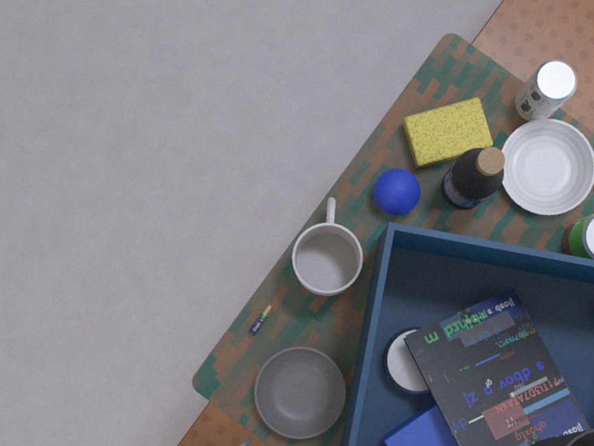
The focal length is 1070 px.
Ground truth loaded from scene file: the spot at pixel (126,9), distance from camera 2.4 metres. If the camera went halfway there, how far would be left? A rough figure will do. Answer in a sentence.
Going by the figure you gave, it's 1.2 metres.
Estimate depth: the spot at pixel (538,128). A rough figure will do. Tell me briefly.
1.4 metres.
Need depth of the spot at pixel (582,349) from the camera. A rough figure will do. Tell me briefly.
Depth: 1.4 metres.
